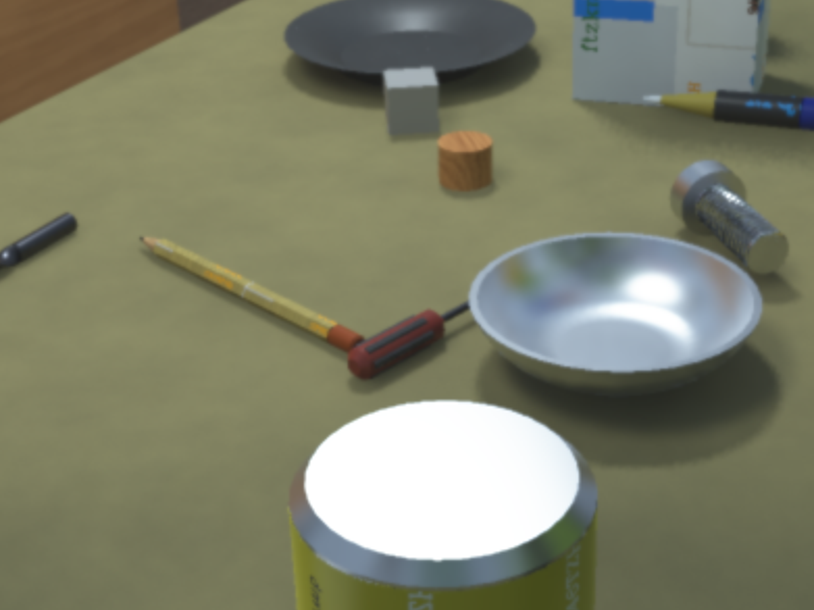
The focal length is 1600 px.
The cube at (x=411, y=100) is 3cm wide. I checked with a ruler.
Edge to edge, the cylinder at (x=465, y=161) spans 3cm.
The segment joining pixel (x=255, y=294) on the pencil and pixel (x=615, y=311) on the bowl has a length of 17cm.
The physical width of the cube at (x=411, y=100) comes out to 3cm.
